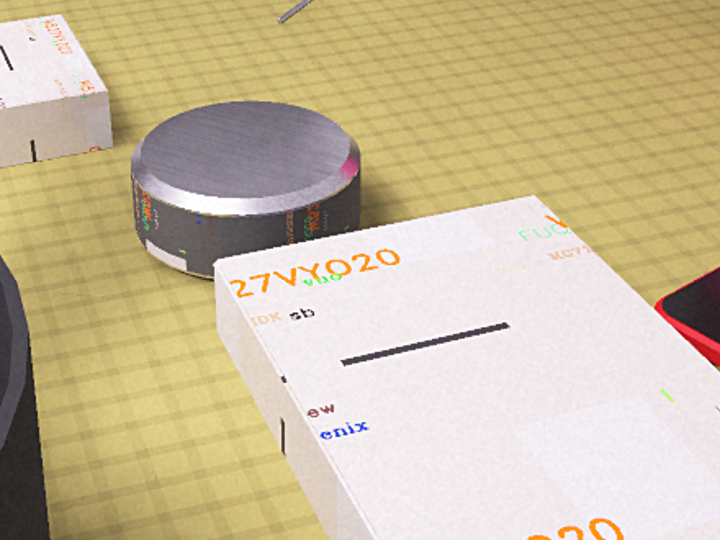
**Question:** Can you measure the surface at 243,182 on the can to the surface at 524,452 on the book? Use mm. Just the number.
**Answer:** 158

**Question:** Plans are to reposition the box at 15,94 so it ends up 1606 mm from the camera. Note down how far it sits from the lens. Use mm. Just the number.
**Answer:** 551

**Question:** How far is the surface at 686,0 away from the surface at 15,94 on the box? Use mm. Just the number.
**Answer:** 356

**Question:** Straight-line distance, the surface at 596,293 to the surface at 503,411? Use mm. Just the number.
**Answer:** 68

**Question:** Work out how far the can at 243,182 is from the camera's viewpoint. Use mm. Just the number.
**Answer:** 476

